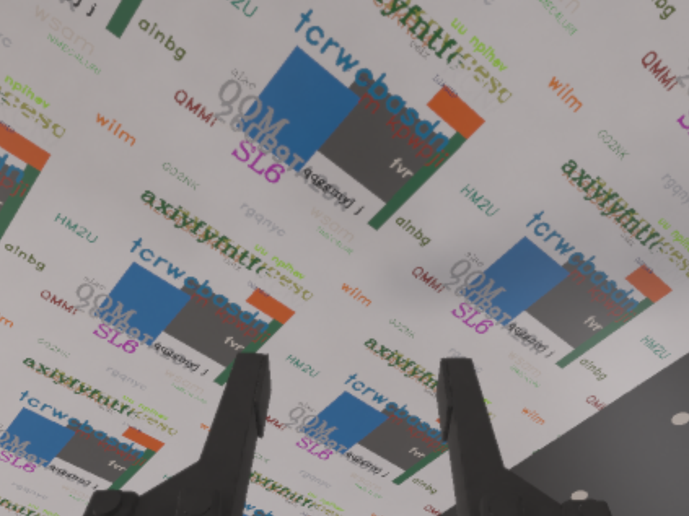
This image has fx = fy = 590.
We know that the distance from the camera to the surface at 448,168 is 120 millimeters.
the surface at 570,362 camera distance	147 millimeters
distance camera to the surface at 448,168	120 millimeters
